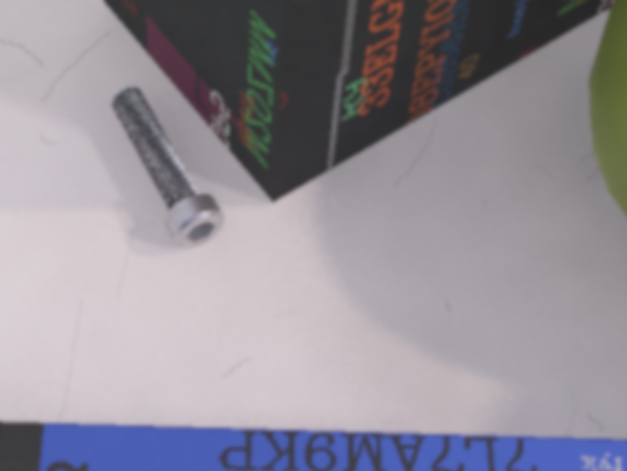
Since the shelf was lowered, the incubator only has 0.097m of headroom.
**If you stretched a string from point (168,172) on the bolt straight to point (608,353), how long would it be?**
My estimate is 0.077m.

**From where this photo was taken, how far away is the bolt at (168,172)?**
0.272m.

